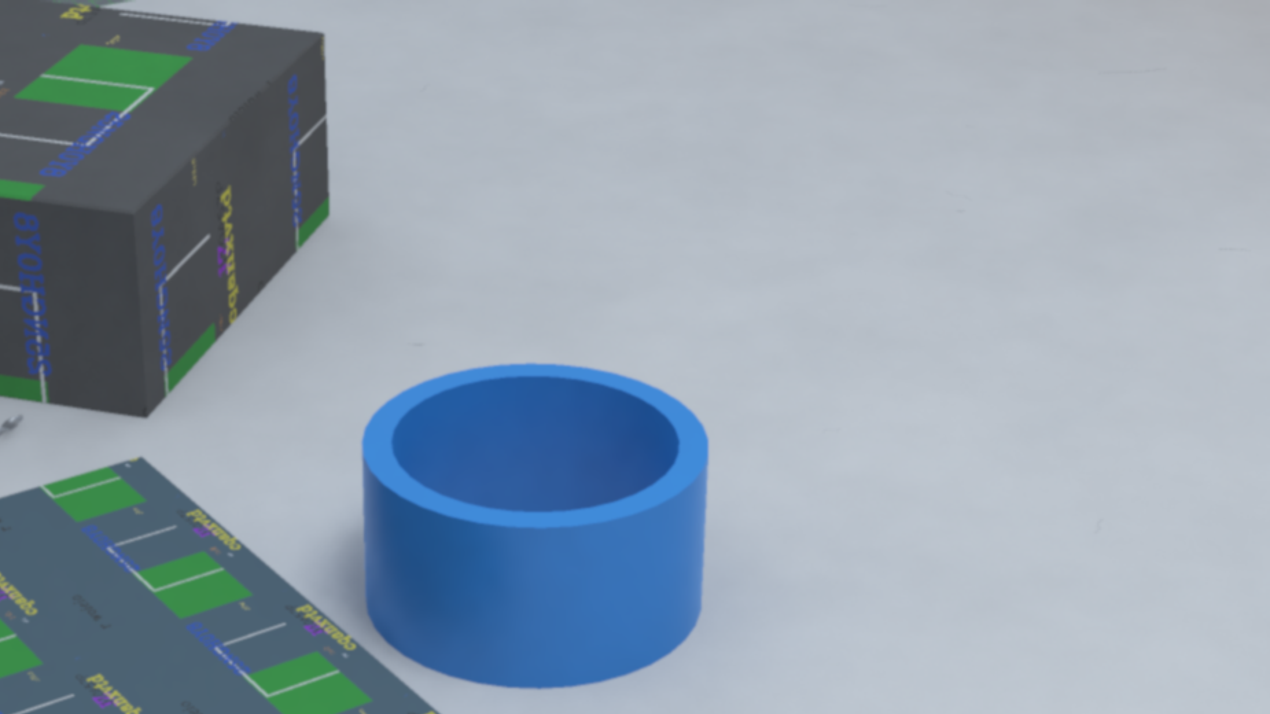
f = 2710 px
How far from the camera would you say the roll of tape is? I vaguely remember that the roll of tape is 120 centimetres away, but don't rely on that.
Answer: about 68.2 centimetres
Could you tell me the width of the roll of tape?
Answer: about 8.9 centimetres
